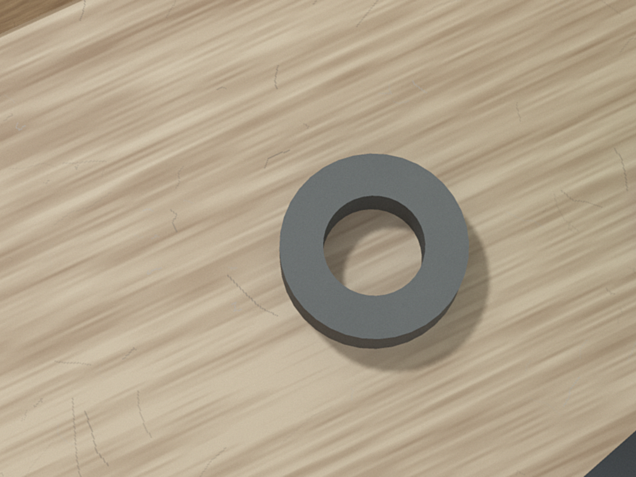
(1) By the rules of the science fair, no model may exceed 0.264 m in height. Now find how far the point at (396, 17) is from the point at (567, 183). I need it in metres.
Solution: 0.079
